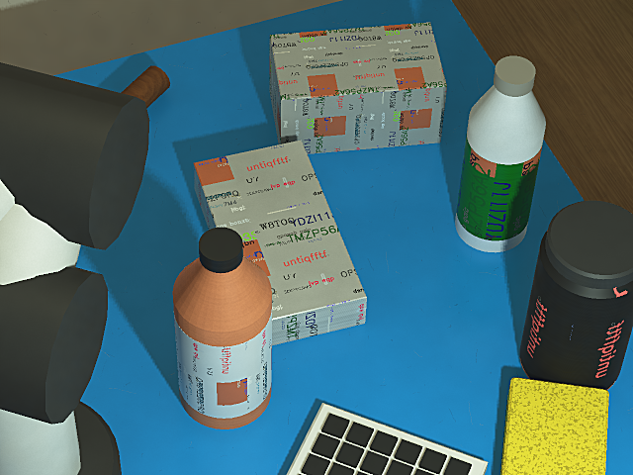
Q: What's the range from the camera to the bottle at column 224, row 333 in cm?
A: 116.9 cm
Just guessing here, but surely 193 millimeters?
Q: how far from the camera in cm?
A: 116.9 cm
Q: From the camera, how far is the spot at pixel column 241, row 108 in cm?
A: 147.1 cm
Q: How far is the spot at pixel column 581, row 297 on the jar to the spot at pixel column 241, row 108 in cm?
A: 41 cm
